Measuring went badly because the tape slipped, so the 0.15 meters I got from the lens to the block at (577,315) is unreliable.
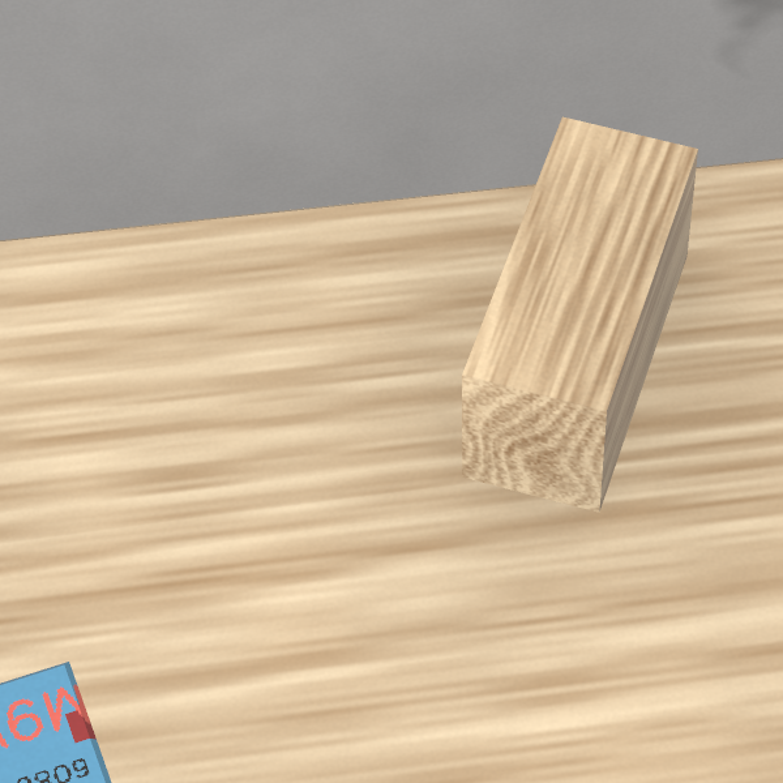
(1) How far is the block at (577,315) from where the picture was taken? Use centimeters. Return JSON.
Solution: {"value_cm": 46.7}
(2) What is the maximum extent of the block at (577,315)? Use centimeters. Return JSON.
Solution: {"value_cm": 6.3}
